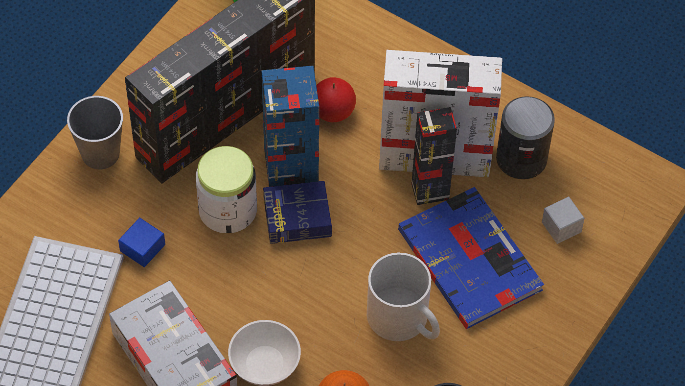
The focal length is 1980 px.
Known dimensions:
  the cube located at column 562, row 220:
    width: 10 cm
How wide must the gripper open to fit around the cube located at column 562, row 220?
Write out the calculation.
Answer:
True span = 10.0 cm (from the question)
So the width is 10.0 cm.
